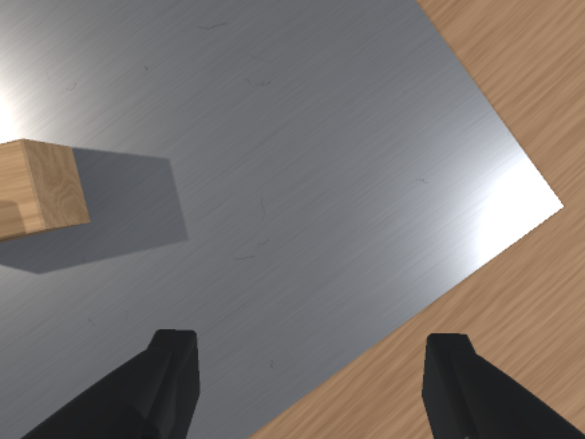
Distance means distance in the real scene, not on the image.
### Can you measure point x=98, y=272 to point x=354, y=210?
15.2 centimetres

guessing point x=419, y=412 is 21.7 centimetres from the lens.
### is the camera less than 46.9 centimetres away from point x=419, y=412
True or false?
true

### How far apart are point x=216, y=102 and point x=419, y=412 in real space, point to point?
21.6 centimetres

